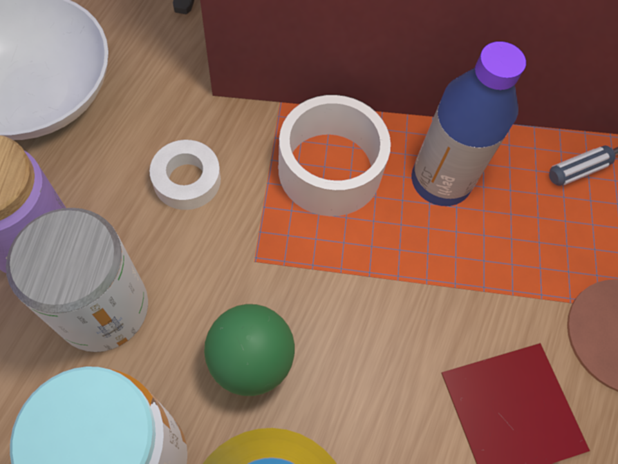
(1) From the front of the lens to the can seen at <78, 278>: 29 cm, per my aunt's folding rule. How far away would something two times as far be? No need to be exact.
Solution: 58 cm
